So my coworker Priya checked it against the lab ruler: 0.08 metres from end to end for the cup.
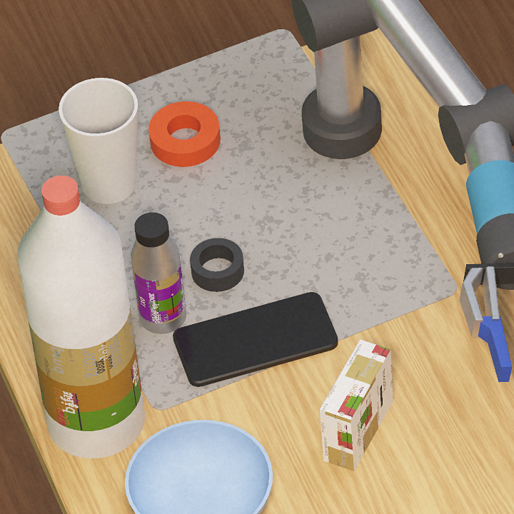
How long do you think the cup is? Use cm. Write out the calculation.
Real size = 8.0 cm, as given
No estimate is needed, so the answer is 8.0 cm.
